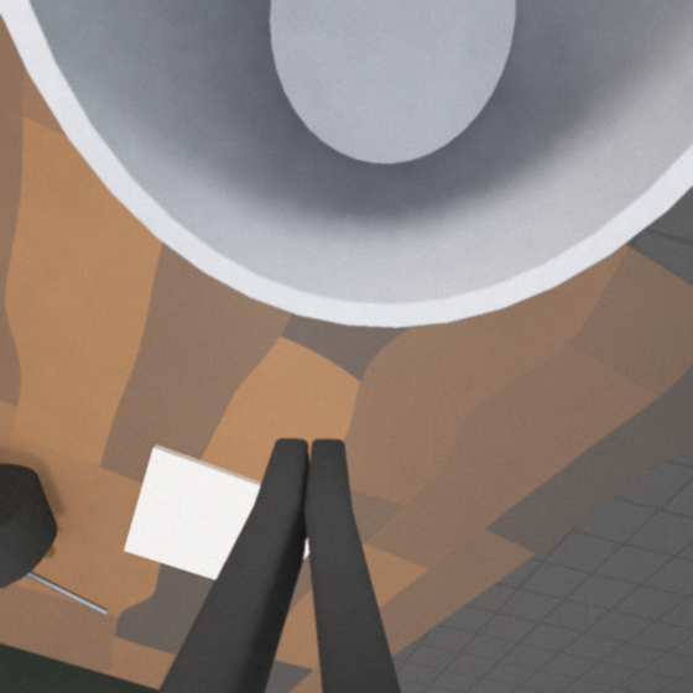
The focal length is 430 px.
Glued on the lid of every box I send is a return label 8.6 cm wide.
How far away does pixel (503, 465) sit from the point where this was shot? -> 19.6 cm.
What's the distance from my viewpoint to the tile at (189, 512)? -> 23 cm.
